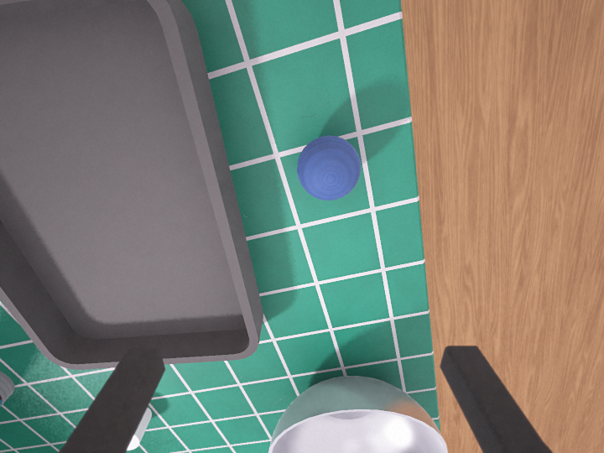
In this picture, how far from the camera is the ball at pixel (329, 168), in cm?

16.6 centimetres

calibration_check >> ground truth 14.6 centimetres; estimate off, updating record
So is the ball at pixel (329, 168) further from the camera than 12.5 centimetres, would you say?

Yes

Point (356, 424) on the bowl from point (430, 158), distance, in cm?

85.8 centimetres

